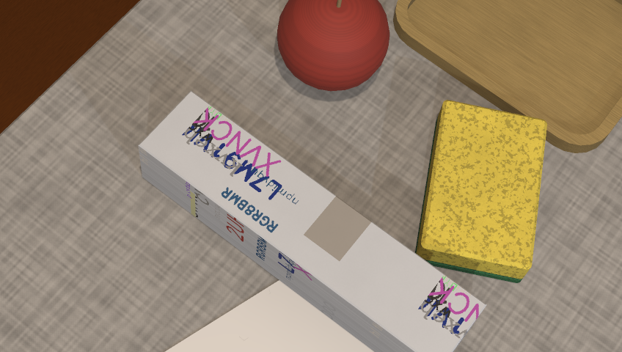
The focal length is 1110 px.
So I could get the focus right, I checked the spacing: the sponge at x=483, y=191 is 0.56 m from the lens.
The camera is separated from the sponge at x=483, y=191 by 0.56 m.
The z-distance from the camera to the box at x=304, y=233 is 0.53 m.
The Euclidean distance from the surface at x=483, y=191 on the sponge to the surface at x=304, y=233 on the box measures 0.1 m.
